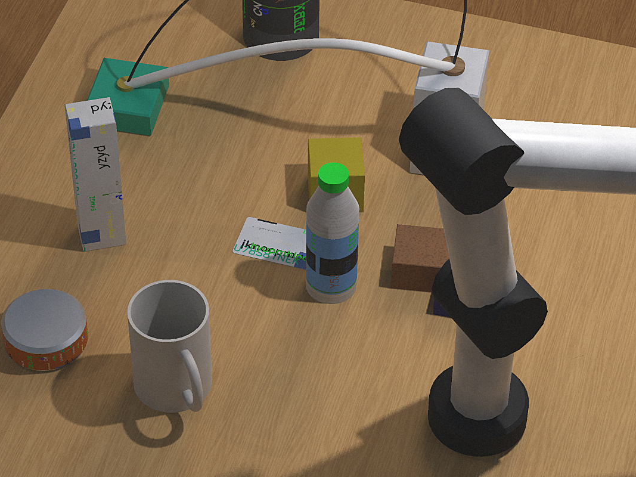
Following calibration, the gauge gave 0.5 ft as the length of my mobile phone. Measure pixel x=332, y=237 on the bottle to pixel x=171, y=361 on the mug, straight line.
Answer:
Around 0.7 ft.
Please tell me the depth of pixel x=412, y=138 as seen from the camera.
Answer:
Approximately 5.9 ft.
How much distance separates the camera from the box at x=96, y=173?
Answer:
The depth is 7.2 ft.
